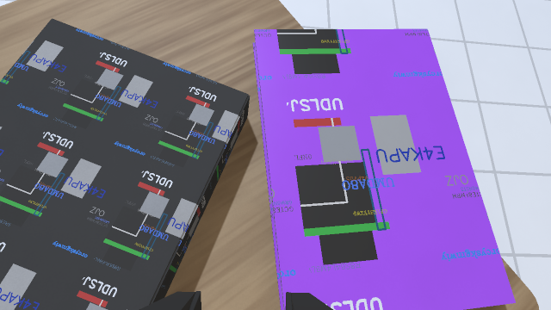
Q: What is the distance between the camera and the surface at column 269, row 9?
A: 10.4 inches
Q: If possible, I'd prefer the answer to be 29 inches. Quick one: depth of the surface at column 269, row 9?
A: 10.4 inches
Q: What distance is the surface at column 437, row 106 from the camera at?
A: 9.2 inches
